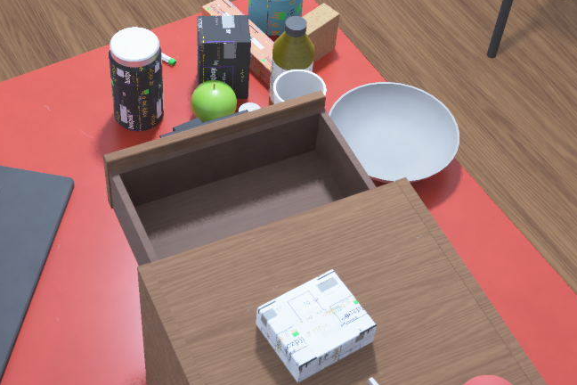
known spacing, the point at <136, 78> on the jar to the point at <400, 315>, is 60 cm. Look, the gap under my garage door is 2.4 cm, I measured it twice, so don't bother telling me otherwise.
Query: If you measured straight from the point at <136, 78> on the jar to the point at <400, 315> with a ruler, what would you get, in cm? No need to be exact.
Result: I get 60 cm.
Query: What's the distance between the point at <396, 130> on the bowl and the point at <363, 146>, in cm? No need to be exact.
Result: I get 6 cm.
